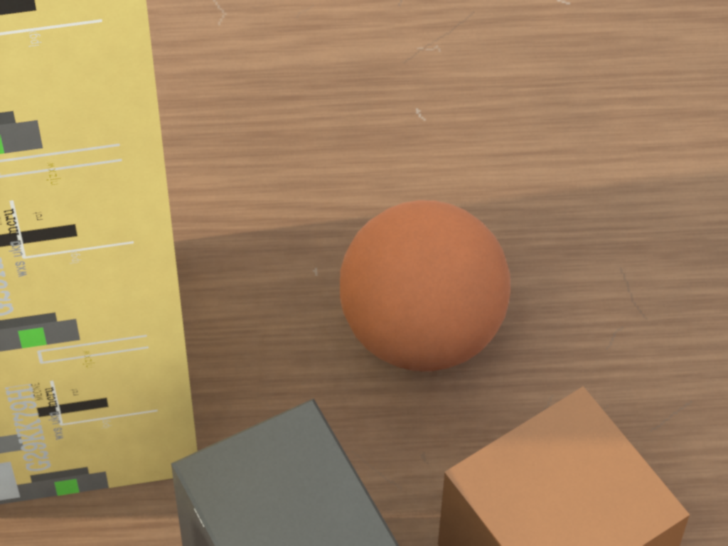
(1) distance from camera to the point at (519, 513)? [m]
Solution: It's 0.508 m away.
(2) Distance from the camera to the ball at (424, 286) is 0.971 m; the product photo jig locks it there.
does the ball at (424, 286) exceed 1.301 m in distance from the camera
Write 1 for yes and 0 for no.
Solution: 0
